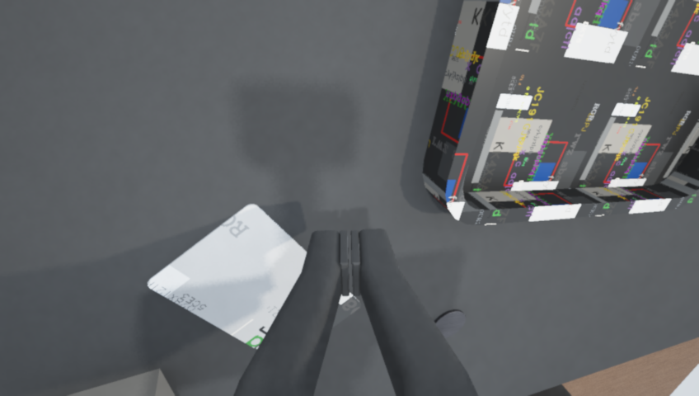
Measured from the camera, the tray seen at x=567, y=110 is 15 centimeters away.
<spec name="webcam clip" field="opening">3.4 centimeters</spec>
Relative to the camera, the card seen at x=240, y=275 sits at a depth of 14 centimeters.
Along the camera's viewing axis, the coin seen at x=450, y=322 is 21 centimeters out.
